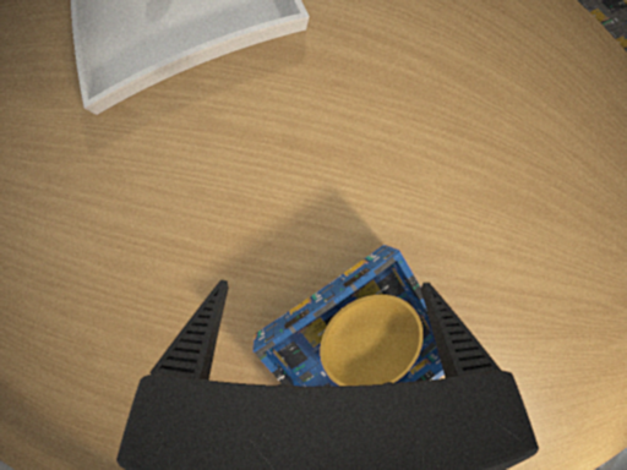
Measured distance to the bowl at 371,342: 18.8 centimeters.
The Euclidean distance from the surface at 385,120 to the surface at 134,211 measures 16.3 centimeters.
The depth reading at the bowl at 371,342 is 18.8 centimeters.
